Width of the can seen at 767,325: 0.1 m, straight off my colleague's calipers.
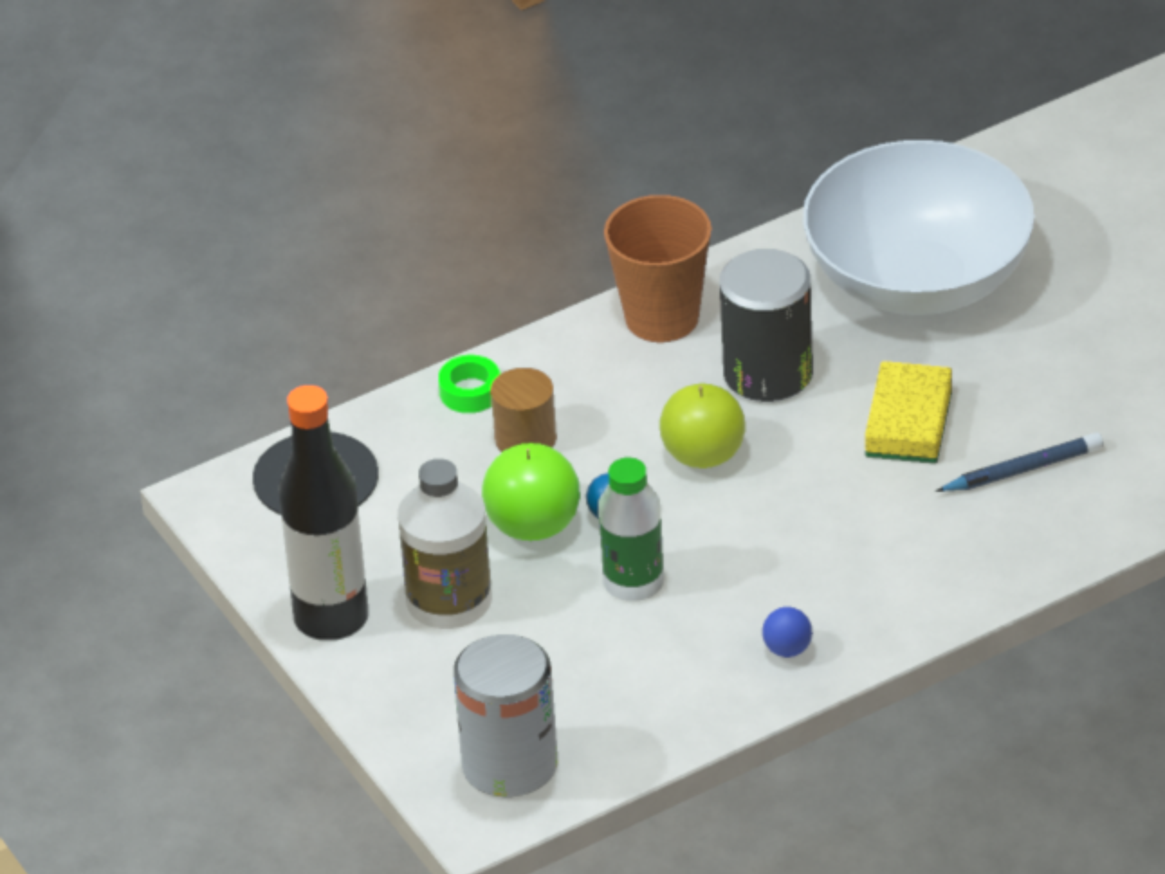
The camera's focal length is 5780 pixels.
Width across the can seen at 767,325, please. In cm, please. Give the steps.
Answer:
Real size ≈ 10.0 cm (given)
So the width is 10.0 cm.
